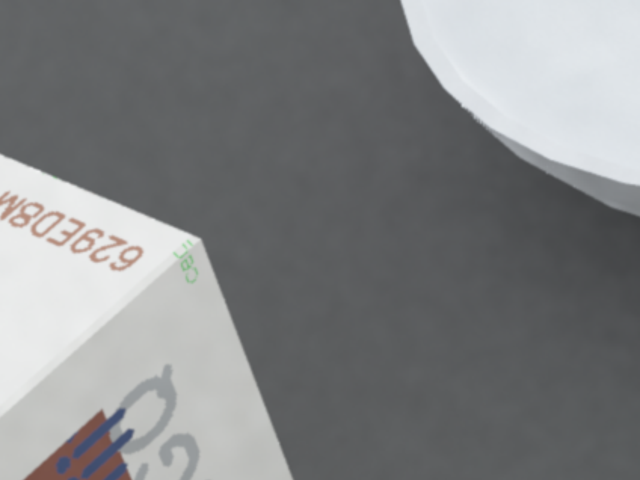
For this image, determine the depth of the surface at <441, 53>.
57.5 cm, roughly.
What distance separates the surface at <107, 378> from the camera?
Approximately 49.5 cm.
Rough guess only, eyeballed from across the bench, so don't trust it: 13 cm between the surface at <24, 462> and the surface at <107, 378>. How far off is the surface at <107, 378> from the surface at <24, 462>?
1.6 cm or so.
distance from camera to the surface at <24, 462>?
I'd say 48.8 cm.
